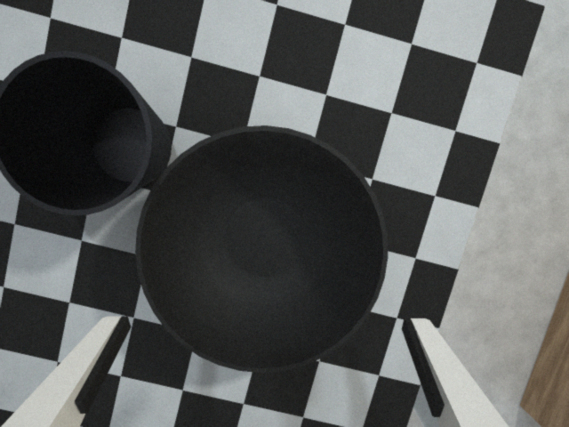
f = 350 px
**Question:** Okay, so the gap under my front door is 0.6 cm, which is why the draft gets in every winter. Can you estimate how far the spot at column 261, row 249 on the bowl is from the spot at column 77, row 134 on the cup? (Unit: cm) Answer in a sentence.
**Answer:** That's roughly 15.1 cm.

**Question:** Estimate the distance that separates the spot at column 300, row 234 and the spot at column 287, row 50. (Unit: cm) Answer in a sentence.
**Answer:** It comes to 13.5 cm.

